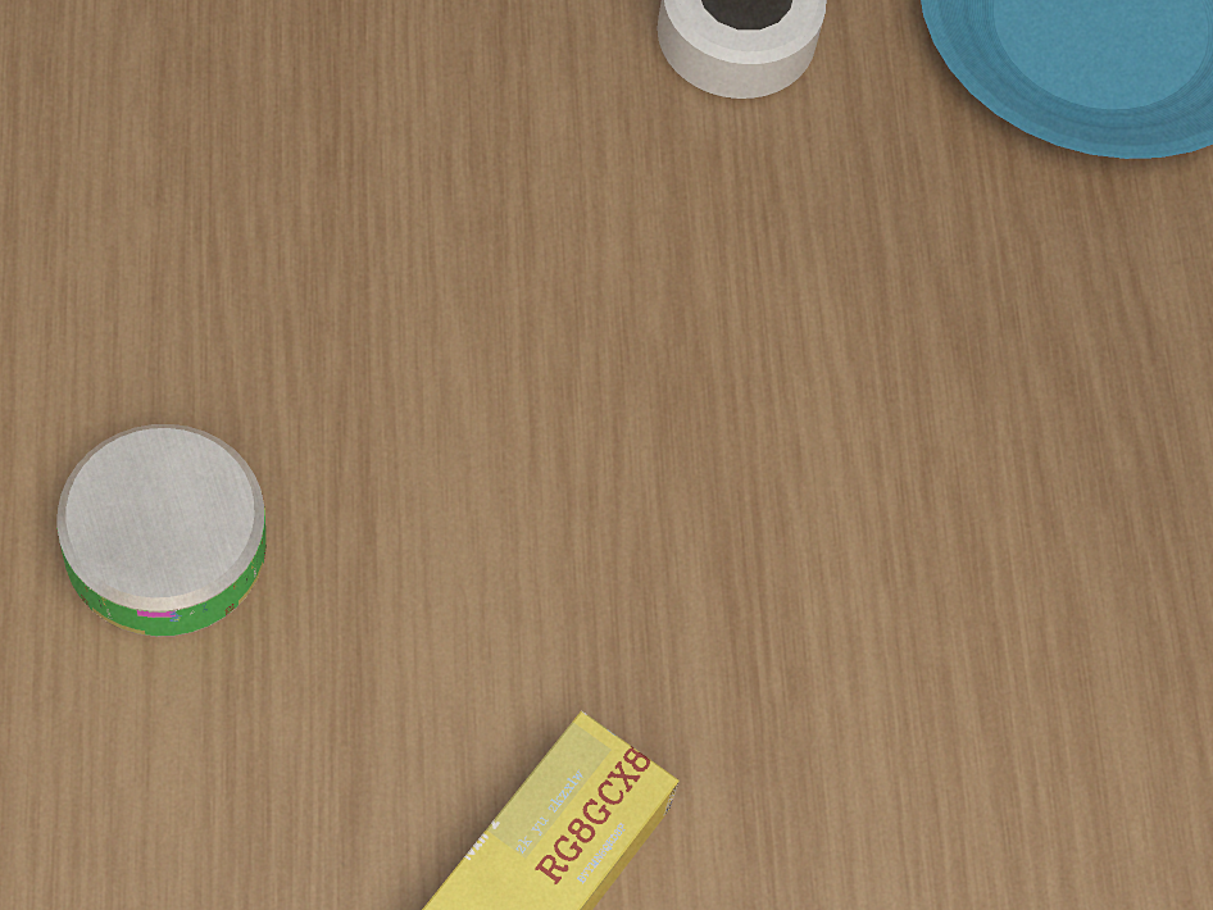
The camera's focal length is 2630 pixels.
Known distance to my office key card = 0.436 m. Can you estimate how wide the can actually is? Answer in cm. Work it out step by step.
Depth ≈ 107.1 cm
Endpoints: (58, 530), (266, 530)
Apparent span = 266 - 58 = 208 px
Physical span = depth × apparent span / focal length = 107.1 × 208 / 2630 = 8.5 cm
